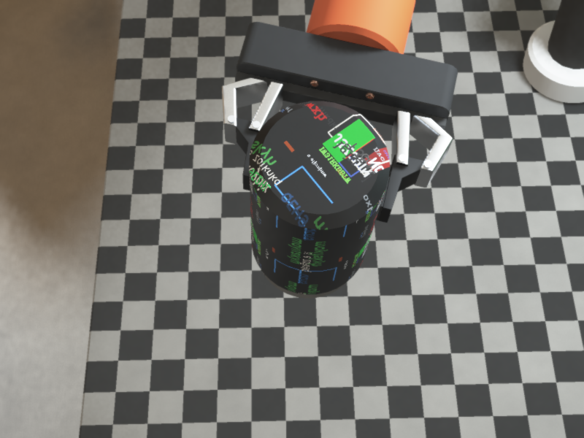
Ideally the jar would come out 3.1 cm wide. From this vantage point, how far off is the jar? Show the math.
Actual size ≈ 7.1 cm
Opposite edges: (250, 201), (383, 197)
Size in the image = sqrt((383 - 250)^2 + (201 - 197)^2) = 133 px
Focal length ≈ 960 px
Depth = focal length * actual size / size in the image = 960 * 7.1 / 133 = 51.2 cm
